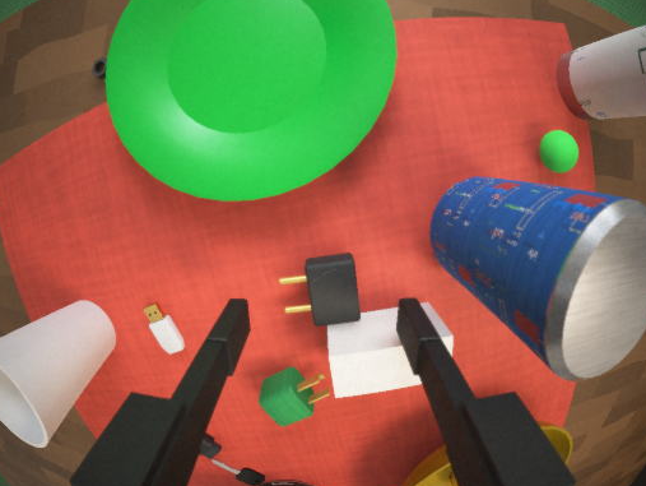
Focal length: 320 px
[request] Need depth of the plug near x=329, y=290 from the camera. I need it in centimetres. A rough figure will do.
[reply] 18
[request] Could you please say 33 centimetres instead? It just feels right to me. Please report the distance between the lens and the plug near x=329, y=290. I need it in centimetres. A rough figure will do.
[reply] 18
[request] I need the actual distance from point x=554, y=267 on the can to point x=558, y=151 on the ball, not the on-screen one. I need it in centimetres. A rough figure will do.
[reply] 13
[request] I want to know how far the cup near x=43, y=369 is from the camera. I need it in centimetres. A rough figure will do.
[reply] 12
